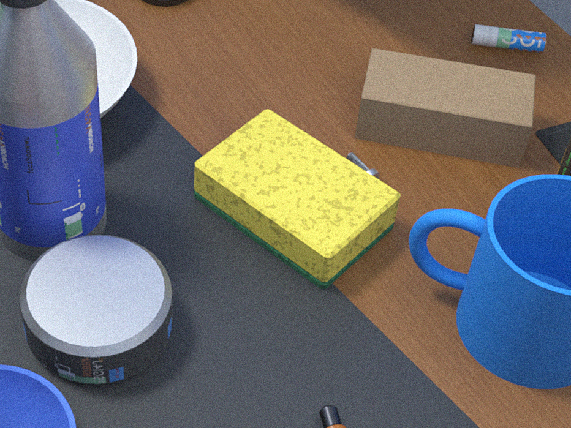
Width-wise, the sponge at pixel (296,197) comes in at 7.5 centimetres.
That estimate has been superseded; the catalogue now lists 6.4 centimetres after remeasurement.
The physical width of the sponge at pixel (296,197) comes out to 6.4 centimetres.
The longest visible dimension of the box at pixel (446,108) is 9.1 centimetres.
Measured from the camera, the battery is 68.4 centimetres away.
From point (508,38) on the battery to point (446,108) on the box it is 10.4 centimetres.
